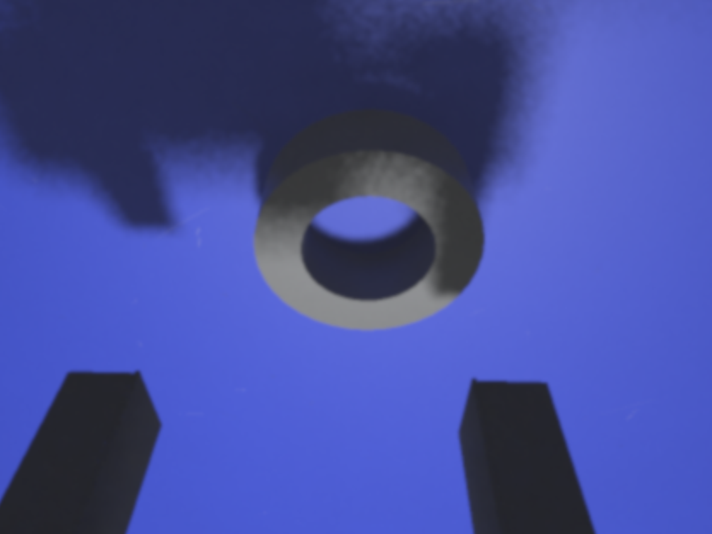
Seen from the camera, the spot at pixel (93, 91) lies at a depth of 11.8 centimeters.
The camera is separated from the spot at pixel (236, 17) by 10.8 centimeters.
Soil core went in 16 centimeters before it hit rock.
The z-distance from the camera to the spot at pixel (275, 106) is 12.1 centimeters.
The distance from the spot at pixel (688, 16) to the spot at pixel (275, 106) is 8.7 centimeters.
